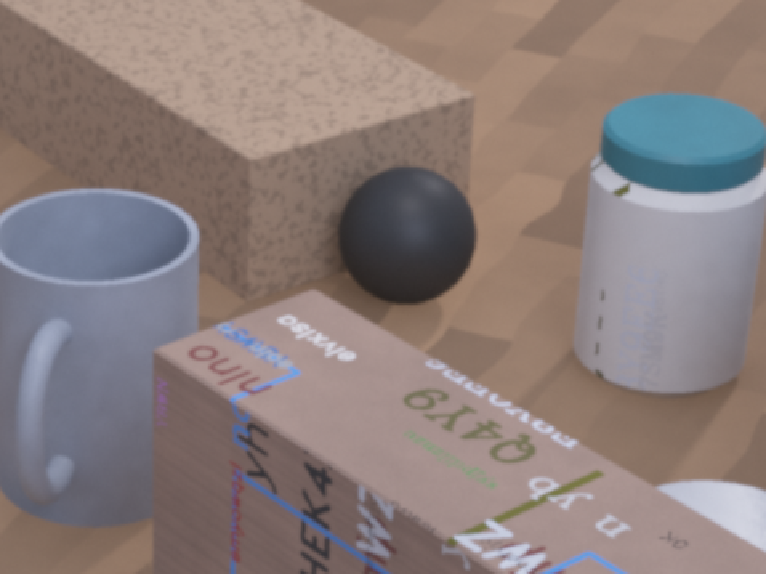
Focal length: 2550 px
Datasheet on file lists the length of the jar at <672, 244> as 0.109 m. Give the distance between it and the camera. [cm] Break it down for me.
True size = 10.9 cm (your figure)
Edge pixels: (657, 397), (687, 96)
Size in pixels = sqrt((687 - 657)^2 + (397 - 96)^2) = 302 px
Depth = focal length * true size / size in pixels = 2550 * 10.9 / 302 = 92.0 cm
